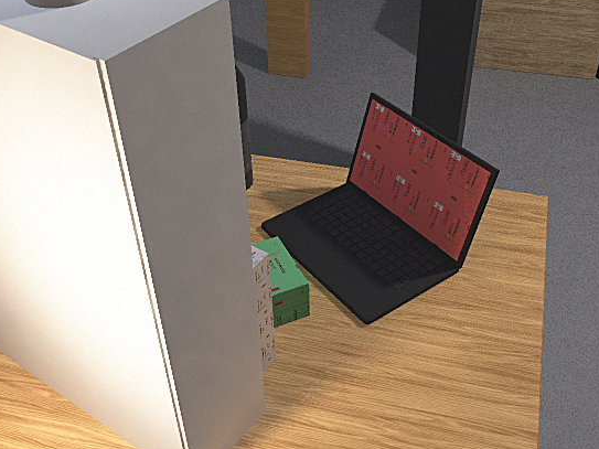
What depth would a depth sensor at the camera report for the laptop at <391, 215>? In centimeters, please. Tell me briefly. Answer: I'd estimate 139.8 cm.
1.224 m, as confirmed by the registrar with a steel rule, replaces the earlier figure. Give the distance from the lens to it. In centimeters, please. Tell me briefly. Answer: According to the information above, 122.4 cm.
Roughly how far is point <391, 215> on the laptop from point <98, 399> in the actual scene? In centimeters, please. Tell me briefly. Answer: 56.1 cm
